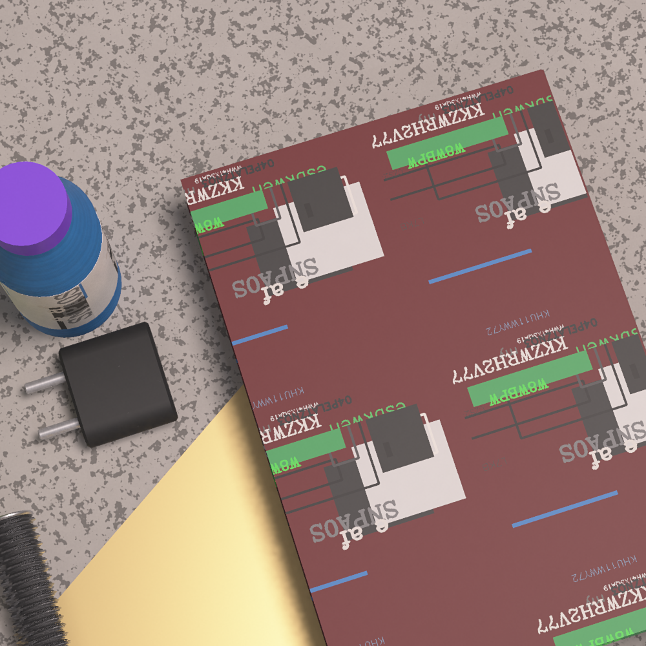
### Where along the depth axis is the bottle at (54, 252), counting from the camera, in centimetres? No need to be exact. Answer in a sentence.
The bottle at (54, 252) has a depth from the camera of 68cm.

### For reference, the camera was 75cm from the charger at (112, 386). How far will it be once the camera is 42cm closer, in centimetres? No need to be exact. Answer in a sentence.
That would be 33cm.

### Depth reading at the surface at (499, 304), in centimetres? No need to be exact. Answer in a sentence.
The depth of the surface at (499, 304) is 74cm.

